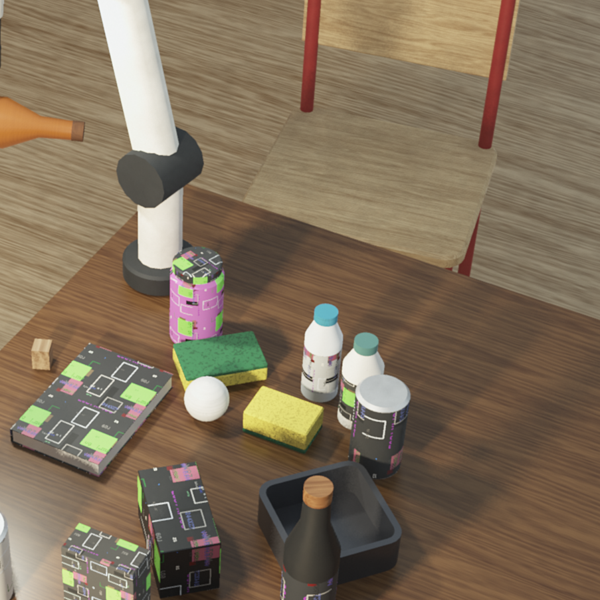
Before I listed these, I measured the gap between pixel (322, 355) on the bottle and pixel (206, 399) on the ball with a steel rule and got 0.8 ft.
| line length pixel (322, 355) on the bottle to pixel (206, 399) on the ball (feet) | 0.8 |
